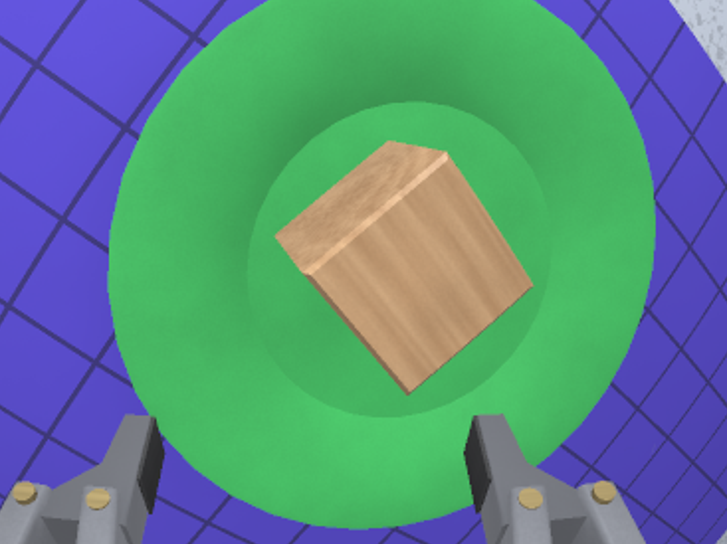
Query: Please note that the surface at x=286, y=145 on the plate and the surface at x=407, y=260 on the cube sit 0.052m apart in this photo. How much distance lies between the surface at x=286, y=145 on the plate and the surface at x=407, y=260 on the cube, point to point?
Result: 0.052m.
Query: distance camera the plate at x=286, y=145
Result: 0.169m.
